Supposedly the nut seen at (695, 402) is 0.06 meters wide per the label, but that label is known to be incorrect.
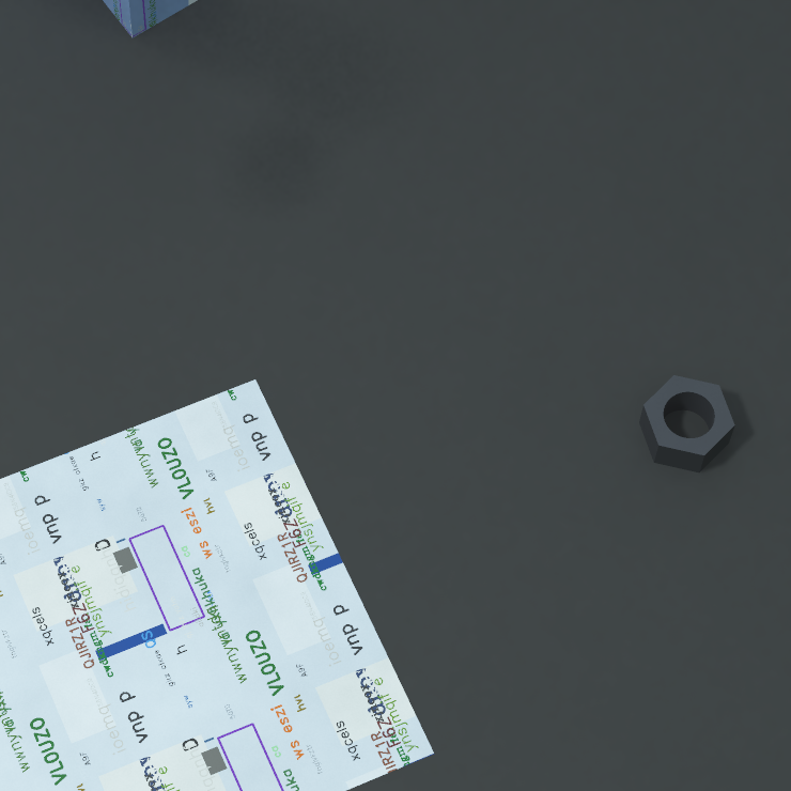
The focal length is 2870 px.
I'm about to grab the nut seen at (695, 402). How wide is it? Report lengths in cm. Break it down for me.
Depth ≈ 137.6 cm
Endpoints: (642, 414), (732, 434)
Size in the image = √((732 - 642)² + (434 - 414)²) = 92 px
Physical size = depth × size in the image / focal length = 137.6 × 92 / 2870 = 4.4 cm
